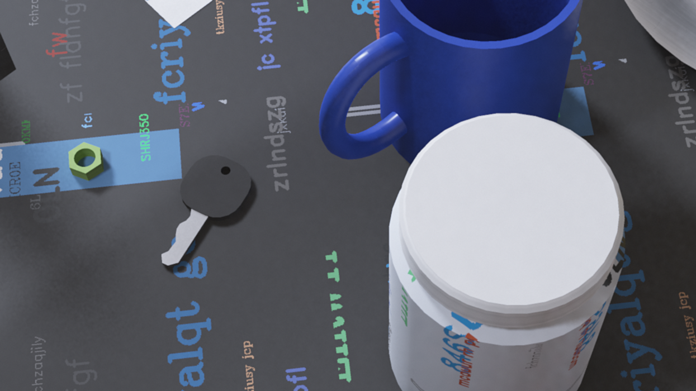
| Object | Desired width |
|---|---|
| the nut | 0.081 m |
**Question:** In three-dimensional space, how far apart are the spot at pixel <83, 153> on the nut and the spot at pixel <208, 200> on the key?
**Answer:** roughly 0.057 m

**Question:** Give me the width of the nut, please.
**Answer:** roughly 0.014 m

